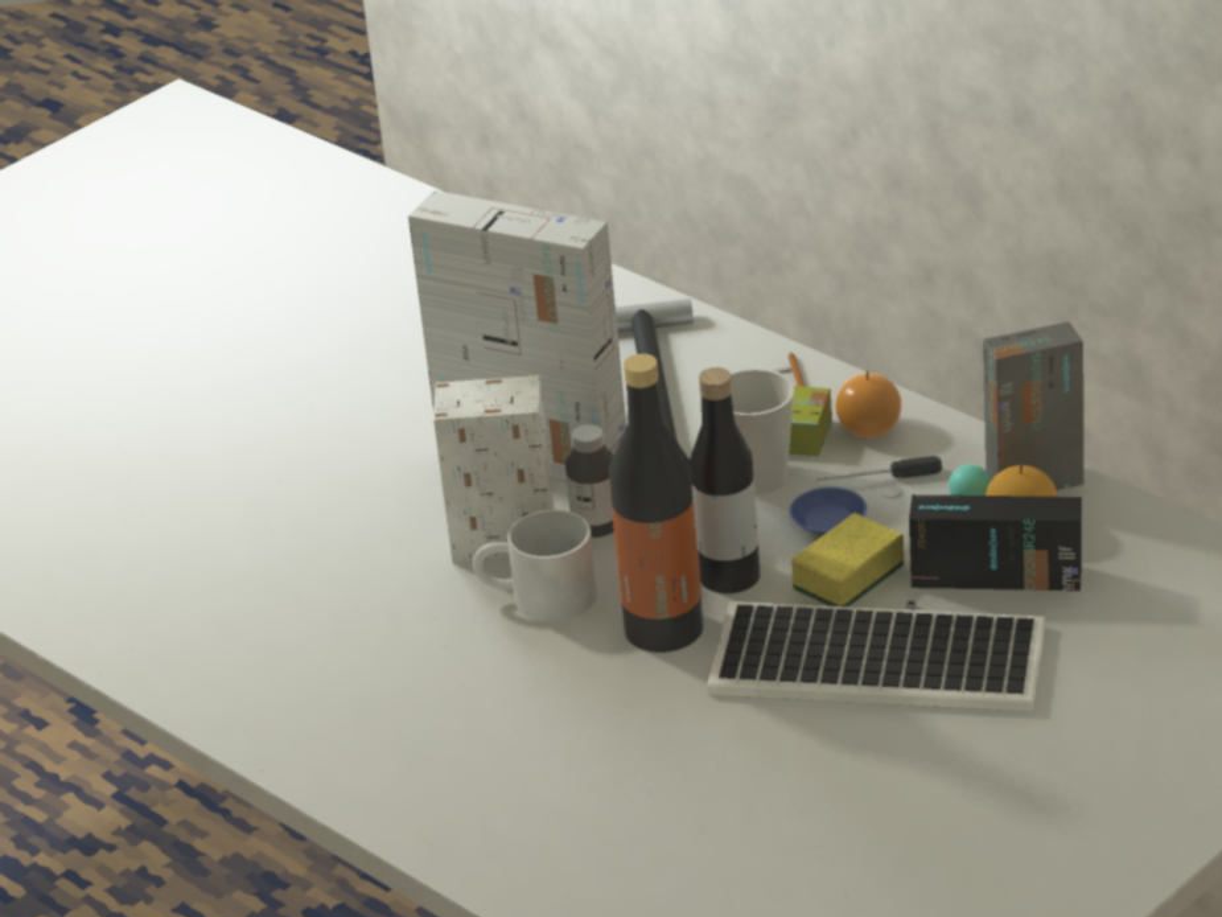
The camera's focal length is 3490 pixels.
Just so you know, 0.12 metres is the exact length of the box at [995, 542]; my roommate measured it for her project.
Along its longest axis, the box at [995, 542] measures 0.12 metres.
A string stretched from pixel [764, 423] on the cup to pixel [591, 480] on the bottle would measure 0.13 metres.
